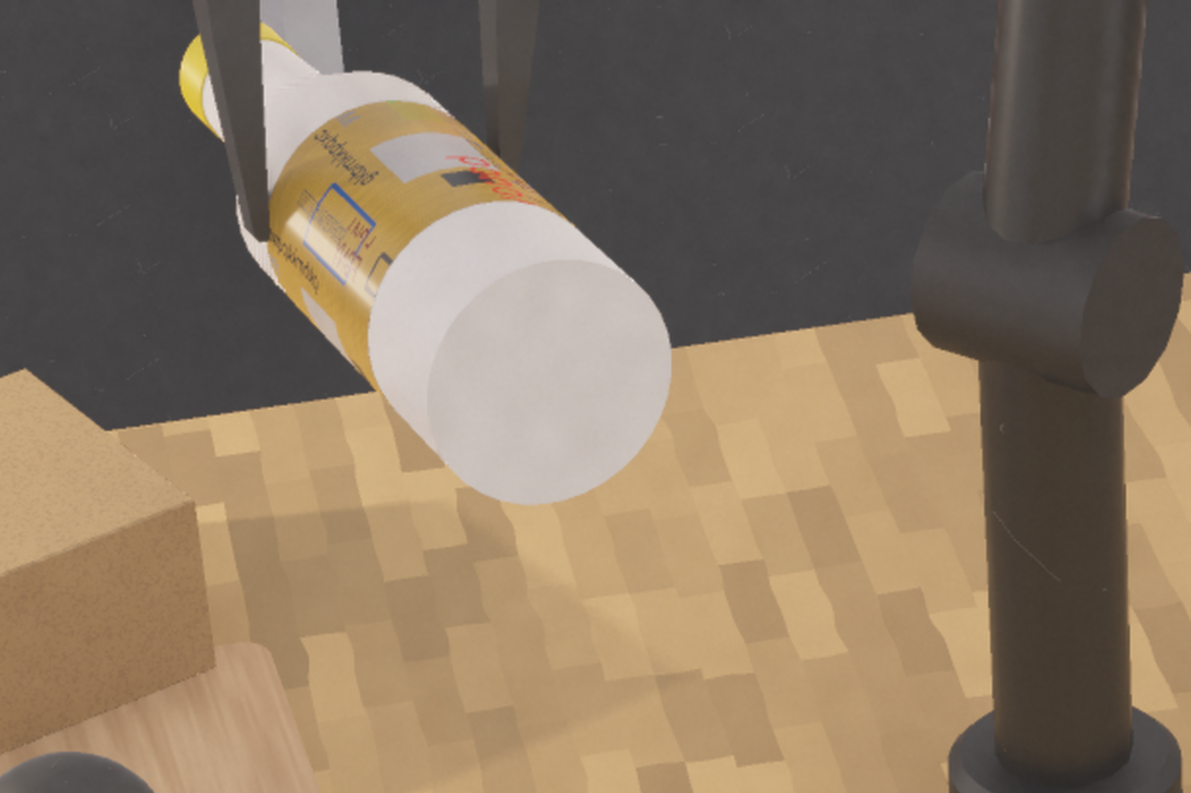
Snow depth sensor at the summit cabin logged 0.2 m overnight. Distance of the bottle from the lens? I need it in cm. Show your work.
Real span ≈ 5.9 cm
Opposite edges: (342, 353), (511, 169)
Span in the image = √((511 - 342)² + (353 - 169)²) = 250 px
Focal length ≈ 5670 px
Distance = focal length · real span / span in the image = 5670 · 5.9 / 250 = 133.8 cm
